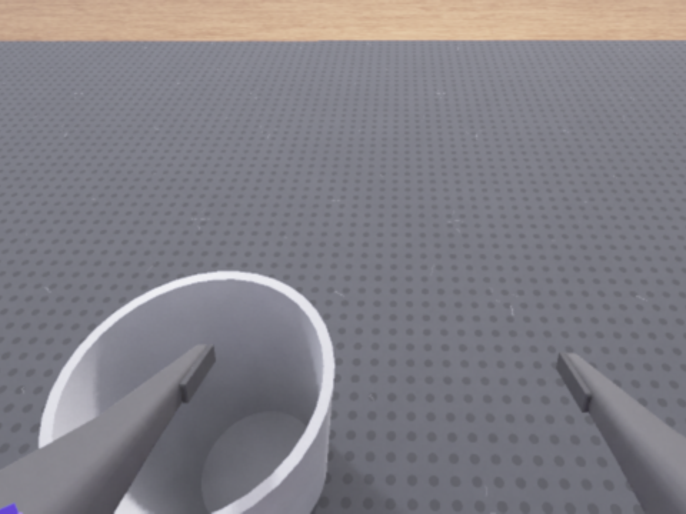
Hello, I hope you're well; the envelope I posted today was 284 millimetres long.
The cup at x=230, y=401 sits 200 millimetres from the camera.
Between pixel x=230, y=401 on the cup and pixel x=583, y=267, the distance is 214 millimetres.
